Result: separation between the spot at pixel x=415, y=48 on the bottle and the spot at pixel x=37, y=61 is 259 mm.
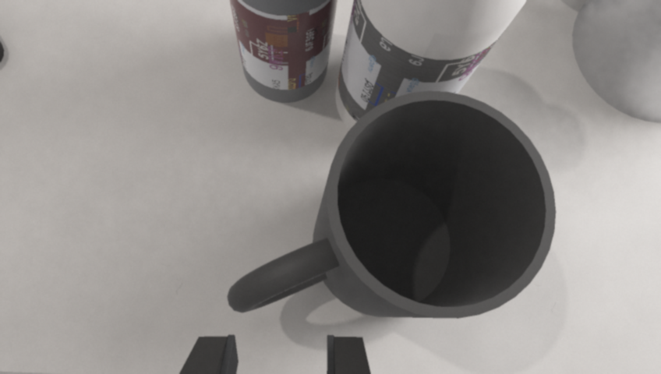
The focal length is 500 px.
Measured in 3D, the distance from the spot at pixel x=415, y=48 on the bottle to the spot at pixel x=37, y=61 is 259 mm.
